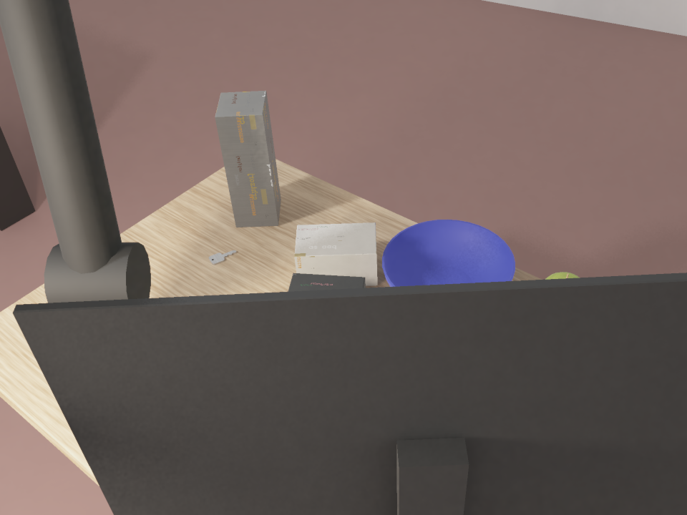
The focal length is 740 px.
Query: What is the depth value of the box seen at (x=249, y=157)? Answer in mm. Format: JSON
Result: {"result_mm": 1167}
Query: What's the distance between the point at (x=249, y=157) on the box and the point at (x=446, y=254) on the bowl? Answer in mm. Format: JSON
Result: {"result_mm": 347}
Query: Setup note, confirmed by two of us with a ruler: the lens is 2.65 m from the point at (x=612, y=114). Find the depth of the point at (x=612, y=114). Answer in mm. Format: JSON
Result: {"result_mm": 2650}
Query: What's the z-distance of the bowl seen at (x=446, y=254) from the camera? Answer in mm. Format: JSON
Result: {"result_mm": 1171}
